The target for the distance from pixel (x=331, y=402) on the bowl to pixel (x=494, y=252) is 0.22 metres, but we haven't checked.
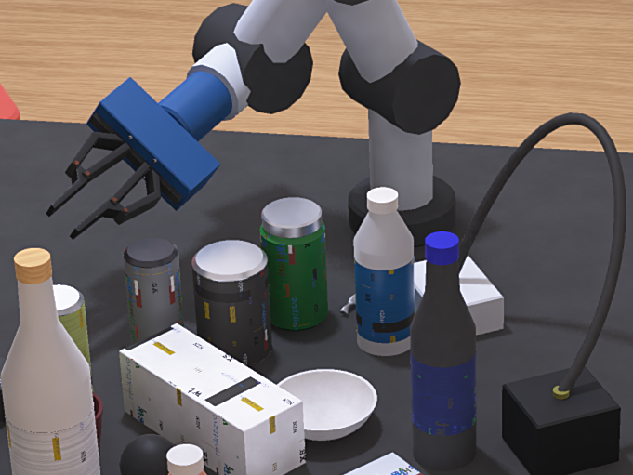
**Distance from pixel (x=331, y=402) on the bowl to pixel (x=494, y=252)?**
0.33 metres

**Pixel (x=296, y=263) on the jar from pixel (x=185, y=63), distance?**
2.47 metres

